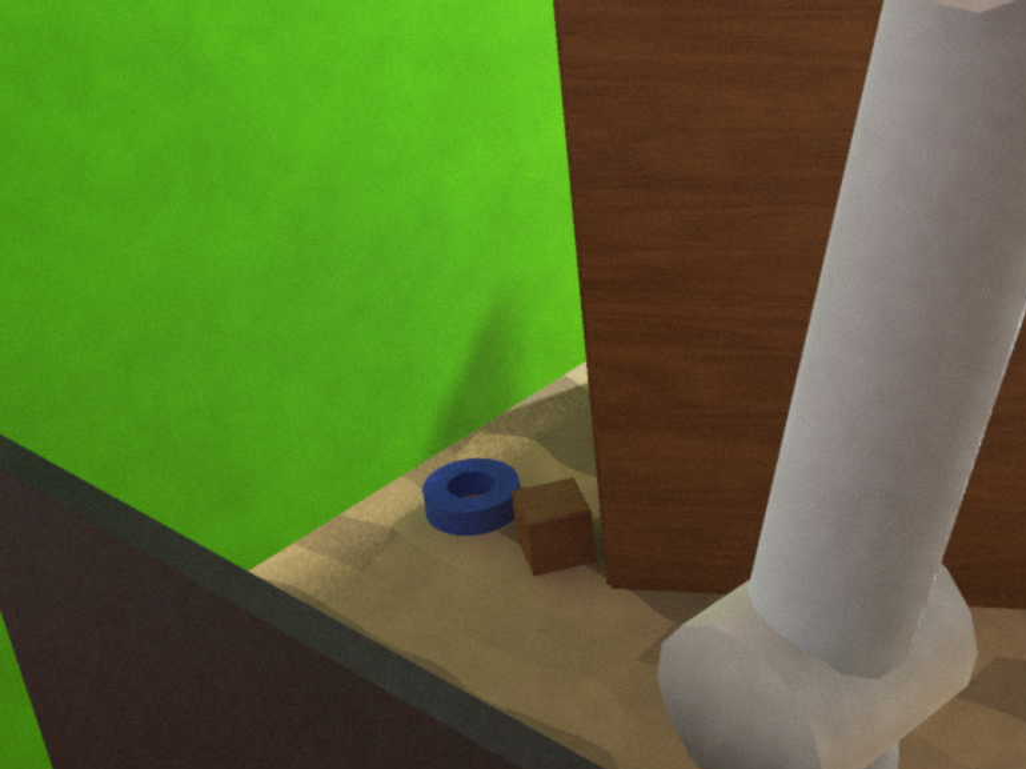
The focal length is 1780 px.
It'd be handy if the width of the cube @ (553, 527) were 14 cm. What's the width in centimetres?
4.8 cm
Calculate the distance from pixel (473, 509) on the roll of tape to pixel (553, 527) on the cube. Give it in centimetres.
7.5 cm
